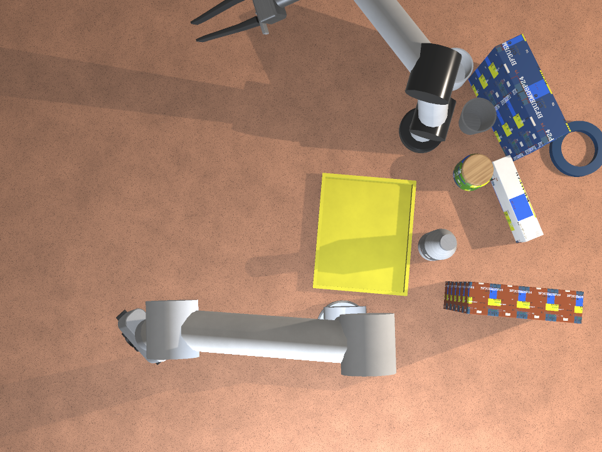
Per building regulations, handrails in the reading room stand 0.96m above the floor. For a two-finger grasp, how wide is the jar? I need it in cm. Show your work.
Depth ≈ 197.7 cm
Edges: (465, 157), (481, 187)
Apparent size = sqrt((481 - 465)^2 + (187 - 157)^2) = 34 px
Focal length ≈ 1000 px
True size = depth * apparent size / focal length = 197.7 * 34 / 1000 = 6.7 cm
